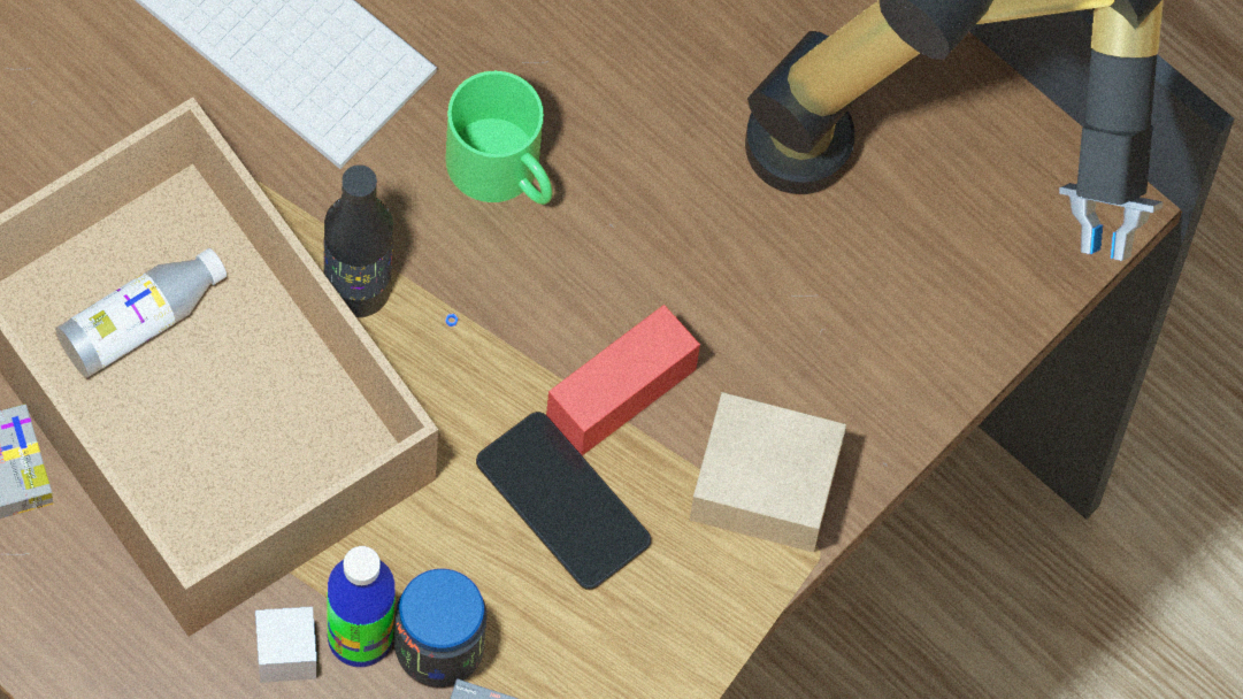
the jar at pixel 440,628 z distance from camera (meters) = 4.91
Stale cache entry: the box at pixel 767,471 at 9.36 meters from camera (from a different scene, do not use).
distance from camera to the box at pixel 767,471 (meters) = 5.02
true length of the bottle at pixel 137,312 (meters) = 0.16
